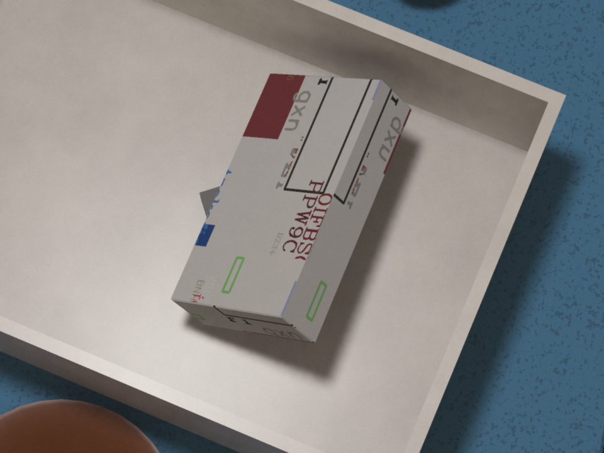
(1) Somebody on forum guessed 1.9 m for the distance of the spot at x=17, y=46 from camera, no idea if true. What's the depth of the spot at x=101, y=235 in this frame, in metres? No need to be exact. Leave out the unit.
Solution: 1.3
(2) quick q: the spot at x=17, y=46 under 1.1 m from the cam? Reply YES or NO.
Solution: NO.
